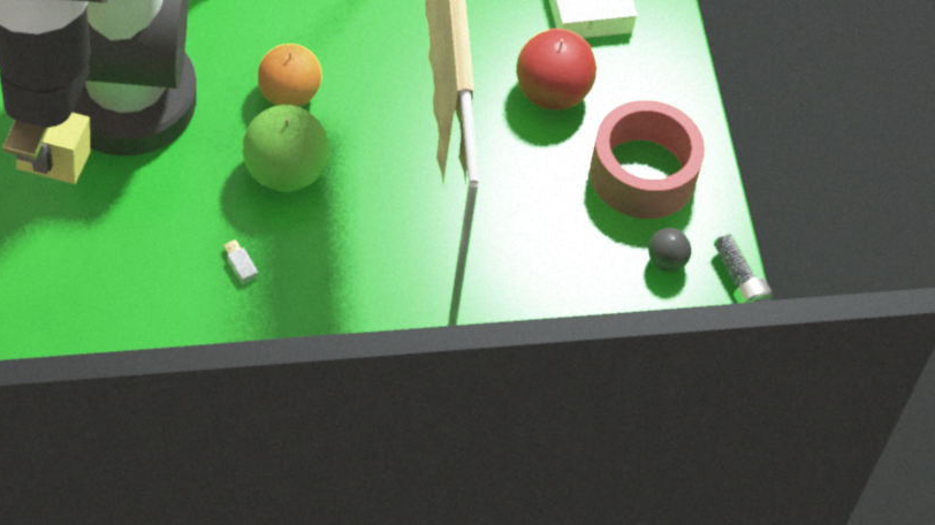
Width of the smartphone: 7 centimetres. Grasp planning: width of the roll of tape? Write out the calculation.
Depth ≈ 210.5 cm
Edge pixels: (594, 144), (699, 174)
Span in pixels = √((699 - 594)² + (174 - 144)²) = 109 px
Focal length ≈ 2320 px
True span = depth · span in pixels / focal length = 210.5 · 109 / 2320 = 9.9 cm
